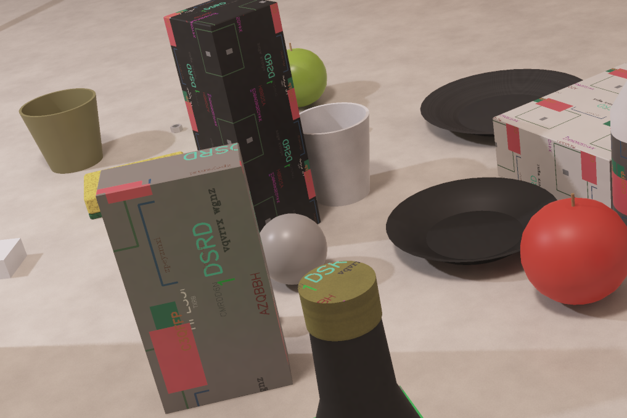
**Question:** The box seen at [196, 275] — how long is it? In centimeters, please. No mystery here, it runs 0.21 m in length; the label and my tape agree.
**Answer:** Using the given value, 21 cm.

